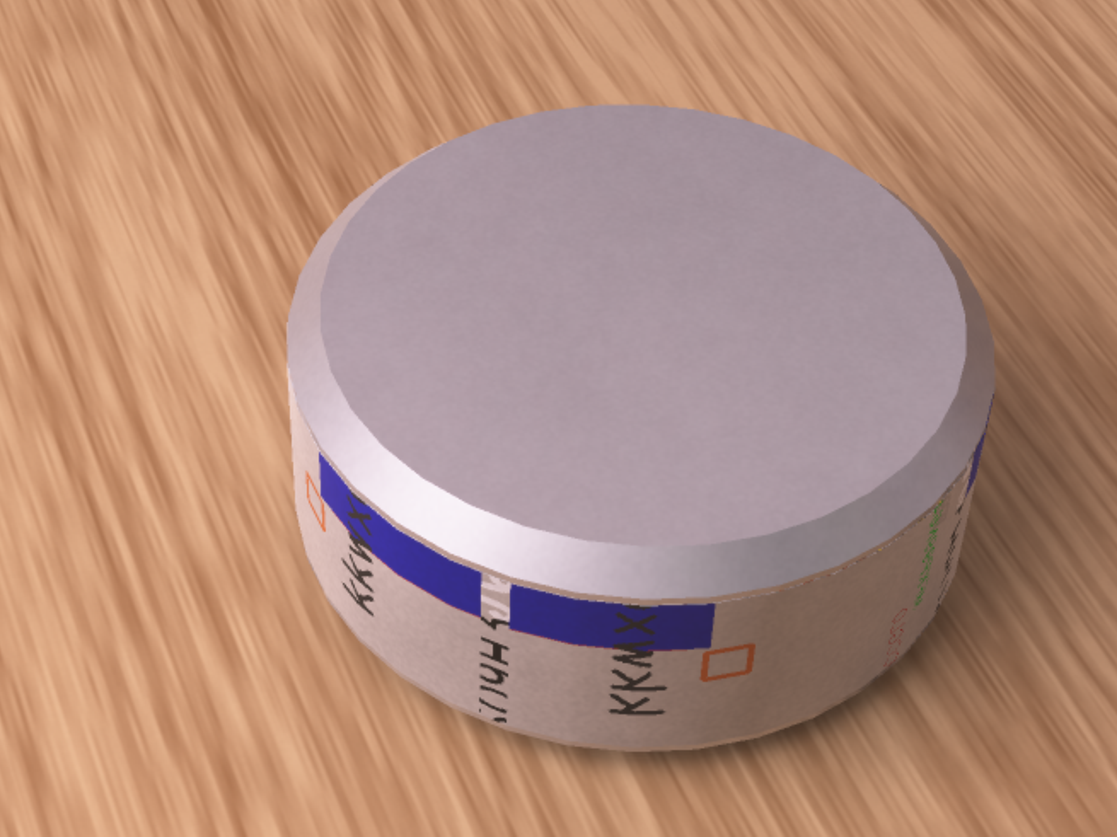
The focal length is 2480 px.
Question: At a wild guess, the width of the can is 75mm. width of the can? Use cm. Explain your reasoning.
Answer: Distance ≈ 28.8 cm
Edges: (292, 427), (986, 427)
Span in the image = 986 − 292 = 694 px
True span = distance × span in the image / focal length = 28.8 × 694 / 2480 = 8.1 cm
